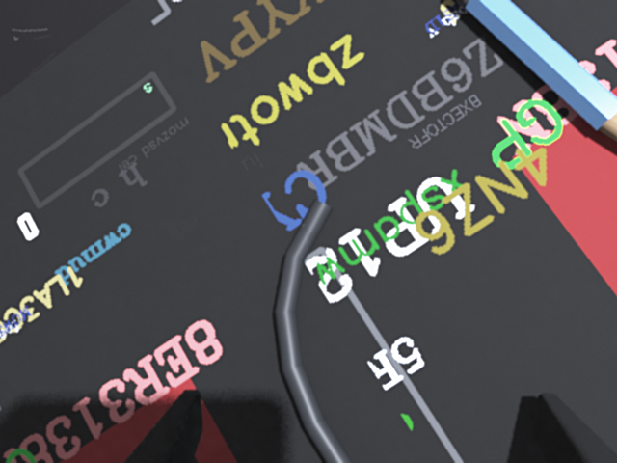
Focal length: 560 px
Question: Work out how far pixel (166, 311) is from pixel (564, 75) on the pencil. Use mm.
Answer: 143 mm

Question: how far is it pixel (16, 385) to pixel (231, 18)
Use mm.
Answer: 146 mm

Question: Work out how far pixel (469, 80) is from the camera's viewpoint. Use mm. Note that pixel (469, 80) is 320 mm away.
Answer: 320 mm

